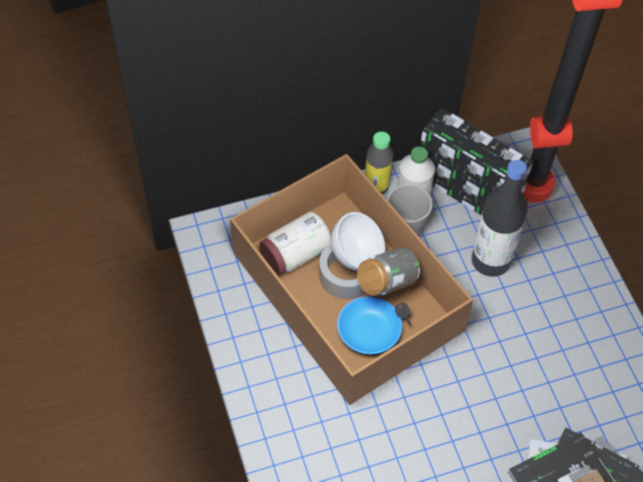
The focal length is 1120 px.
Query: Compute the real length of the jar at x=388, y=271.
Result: It measures roughly 11 cm.
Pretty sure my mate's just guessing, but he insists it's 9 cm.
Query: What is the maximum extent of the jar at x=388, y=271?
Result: 11 cm, roughly.
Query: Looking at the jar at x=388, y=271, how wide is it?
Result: Approximately 7 cm.
